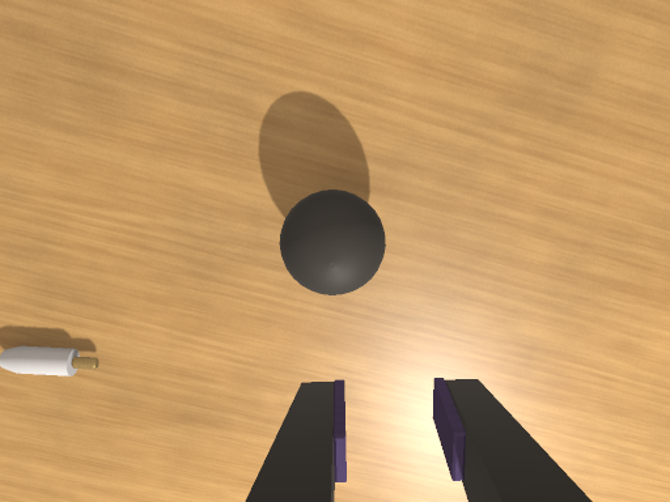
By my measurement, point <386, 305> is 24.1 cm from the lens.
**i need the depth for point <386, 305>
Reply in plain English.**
That's 24.1 cm.

